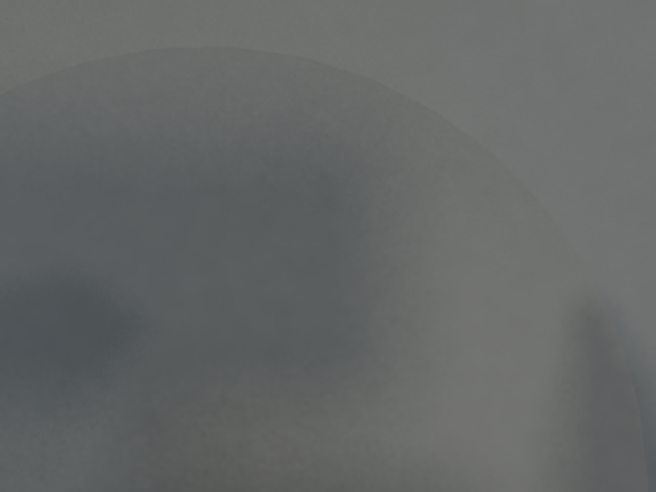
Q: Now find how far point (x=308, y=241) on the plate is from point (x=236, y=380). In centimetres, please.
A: Around 2.3 cm.
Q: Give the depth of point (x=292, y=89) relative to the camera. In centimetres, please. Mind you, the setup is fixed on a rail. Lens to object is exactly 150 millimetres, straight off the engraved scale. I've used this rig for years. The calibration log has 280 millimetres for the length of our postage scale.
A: 15 cm.
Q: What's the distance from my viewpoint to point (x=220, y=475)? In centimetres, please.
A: Around 13.8 cm.
